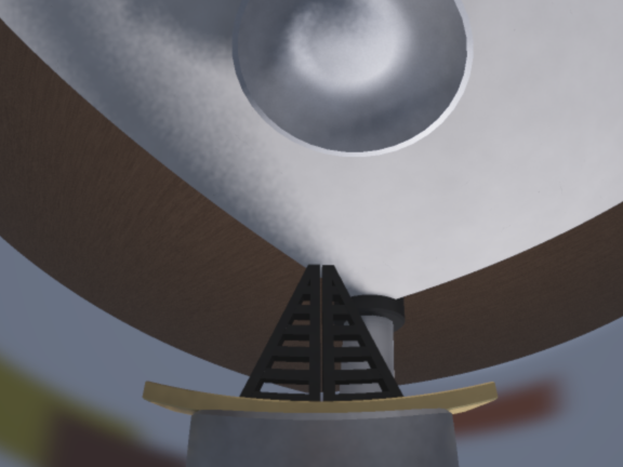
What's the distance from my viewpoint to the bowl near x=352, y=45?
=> 0.128 metres.
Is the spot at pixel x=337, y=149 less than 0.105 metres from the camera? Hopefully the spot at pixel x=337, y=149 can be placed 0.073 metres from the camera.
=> No.
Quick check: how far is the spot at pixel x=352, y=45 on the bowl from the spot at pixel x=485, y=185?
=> 0.138 metres.
